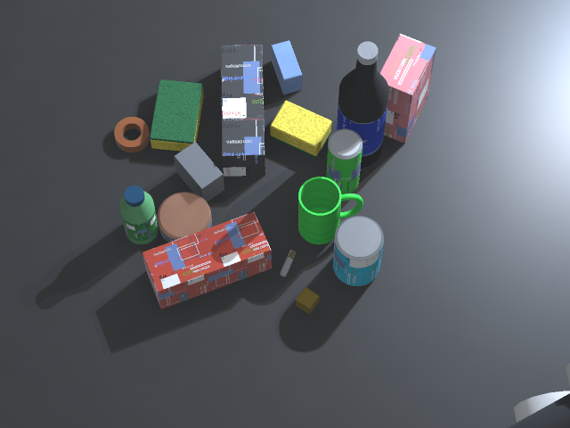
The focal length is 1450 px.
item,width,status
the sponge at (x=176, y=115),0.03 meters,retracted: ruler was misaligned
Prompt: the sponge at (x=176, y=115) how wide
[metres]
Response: 0.07 metres

